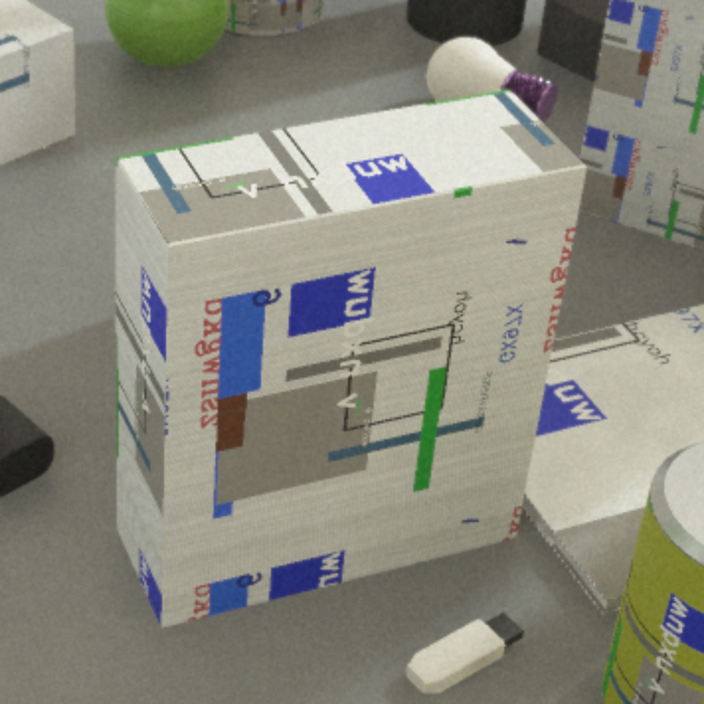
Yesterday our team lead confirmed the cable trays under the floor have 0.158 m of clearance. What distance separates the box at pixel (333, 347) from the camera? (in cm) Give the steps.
Actual size ≈ 17.2 cm
Edges: (118, 396), (556, 319)
Size in the image = √((556 − 118)² + (396 − 319)²) = 445 px
Focal length ≈ 1680 px
Distance from the camera = focal length × actual size / size in the image = 1680 × 17.2 / 445 = 64.9 cm
